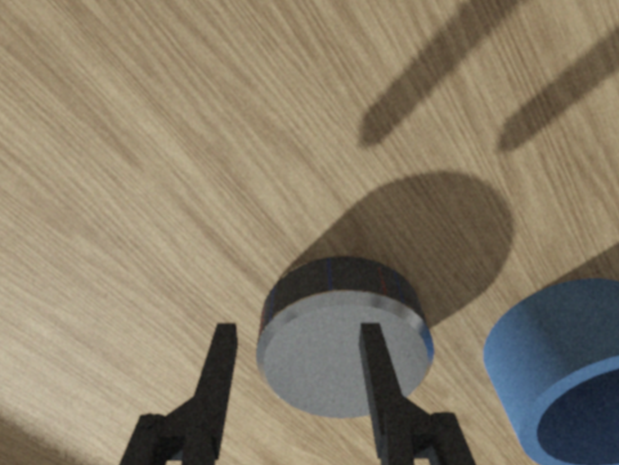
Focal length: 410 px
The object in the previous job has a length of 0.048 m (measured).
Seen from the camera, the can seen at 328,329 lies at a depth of 0.183 m.
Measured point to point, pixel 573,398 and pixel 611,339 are 0.089 m apart.
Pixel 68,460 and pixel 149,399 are 0.098 m apart.
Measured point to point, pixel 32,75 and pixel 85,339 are 0.144 m apart.
